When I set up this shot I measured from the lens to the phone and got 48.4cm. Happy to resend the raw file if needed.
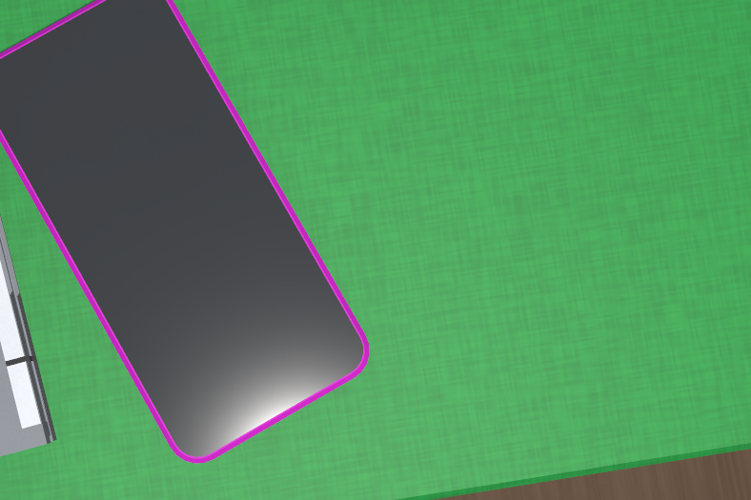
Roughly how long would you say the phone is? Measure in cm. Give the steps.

Depth ≈ 48.4 cm (your figure)
Opposite edges: (60, 20), (283, 418)
Size in the image = sqrt((283 - 60)^2 + (418 - 20)^2) = 456 px
Focal length ≈ 1560 px
Real size = depth * size in the image / focal length = 48.4 * 456 / 1560 = 14.1 cm
